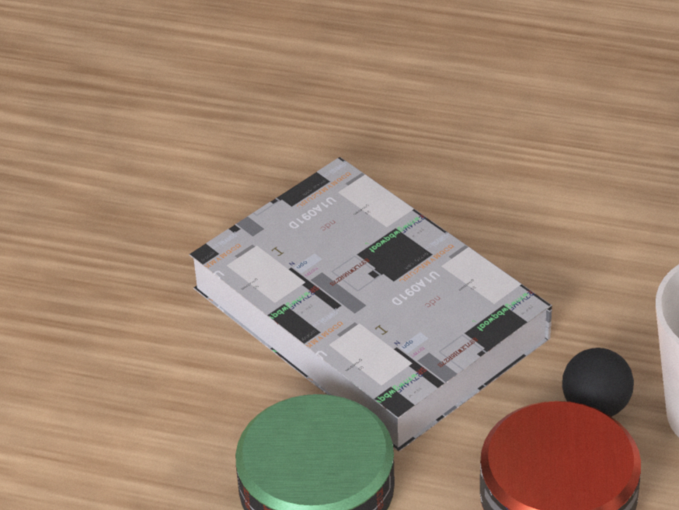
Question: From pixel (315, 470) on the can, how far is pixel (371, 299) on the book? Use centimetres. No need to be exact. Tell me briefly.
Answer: Straight-line distance, pixel (315, 470) on the can to pixel (371, 299) on the book: 13 cm.

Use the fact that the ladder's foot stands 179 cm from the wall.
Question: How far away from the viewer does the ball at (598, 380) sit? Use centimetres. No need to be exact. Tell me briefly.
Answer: Relative to the camera, the ball at (598, 380) sits at a depth of 112 cm.

